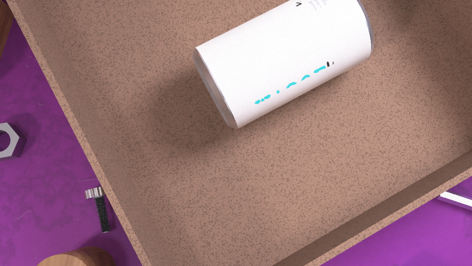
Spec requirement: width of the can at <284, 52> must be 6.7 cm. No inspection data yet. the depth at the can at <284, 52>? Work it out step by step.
True span: about 6.3 cm
Endpoints: (267, 12), (307, 91)
Span in the image = sqrt((307 - 267)^2 + (91 - 12)^2) = 89 px
Focal length: about 470 px
Depth = focal length * true span / span in the image = 470 * 6.3 / 89 = 33.3 cm
